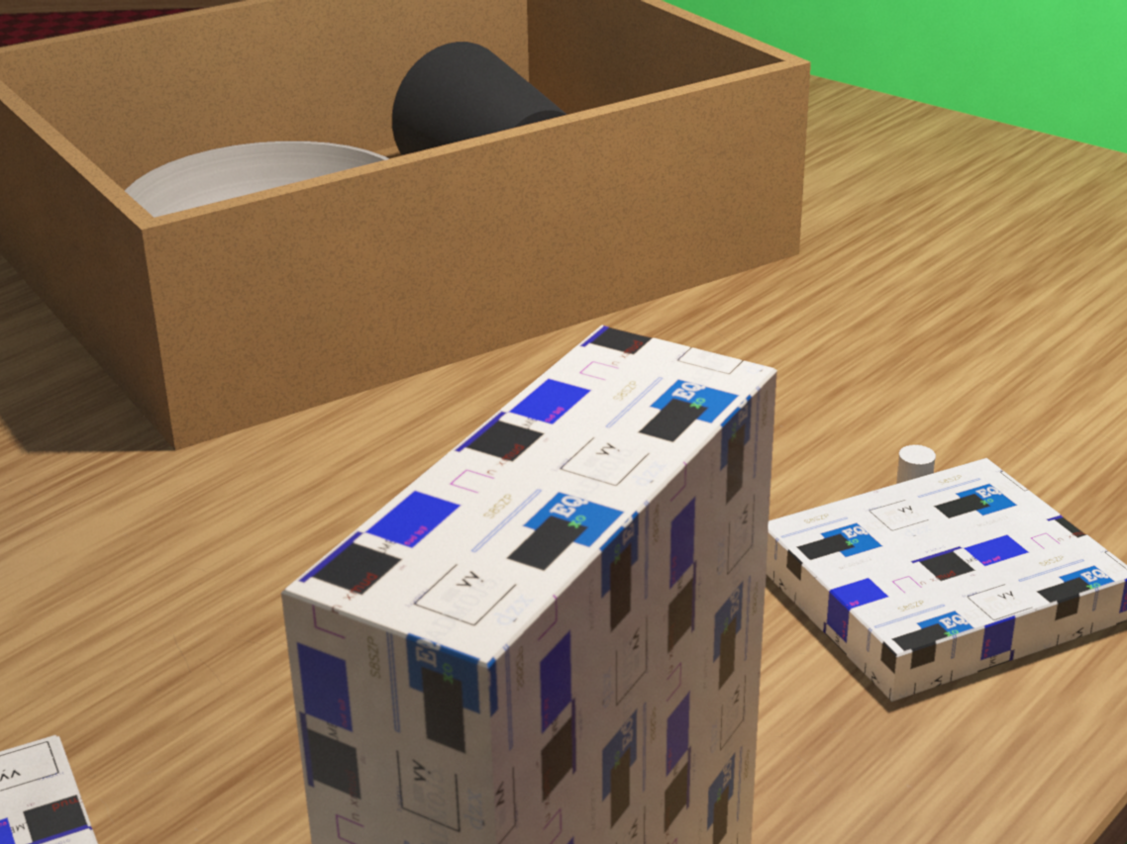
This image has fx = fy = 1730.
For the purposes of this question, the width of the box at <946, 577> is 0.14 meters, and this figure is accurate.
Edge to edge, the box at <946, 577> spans 0.14 meters.
